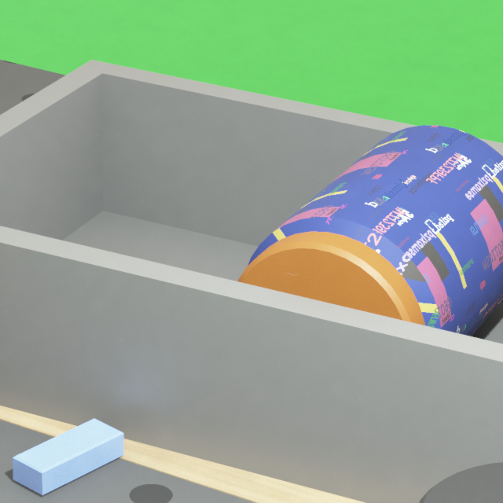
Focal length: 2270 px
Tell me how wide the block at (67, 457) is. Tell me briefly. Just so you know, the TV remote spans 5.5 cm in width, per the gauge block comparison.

1.9 cm wide.

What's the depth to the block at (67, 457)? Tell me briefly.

88.3 cm or so.

